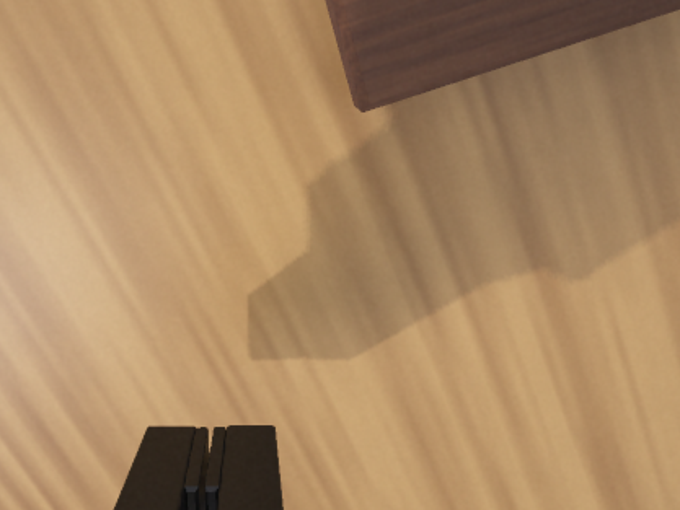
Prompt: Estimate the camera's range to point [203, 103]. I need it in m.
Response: 0.105 meters

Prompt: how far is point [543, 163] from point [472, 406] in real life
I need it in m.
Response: 0.054 meters

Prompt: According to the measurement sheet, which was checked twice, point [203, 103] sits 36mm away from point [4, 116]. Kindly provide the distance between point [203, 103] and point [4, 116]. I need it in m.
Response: 0.036 meters

